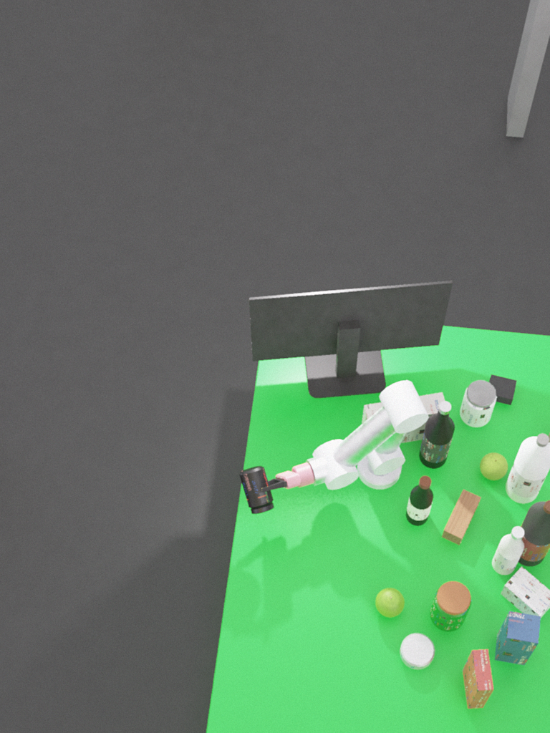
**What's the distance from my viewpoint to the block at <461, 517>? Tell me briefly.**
The depth is 3.17 m.

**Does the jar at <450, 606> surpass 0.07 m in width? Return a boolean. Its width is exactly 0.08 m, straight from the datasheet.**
true

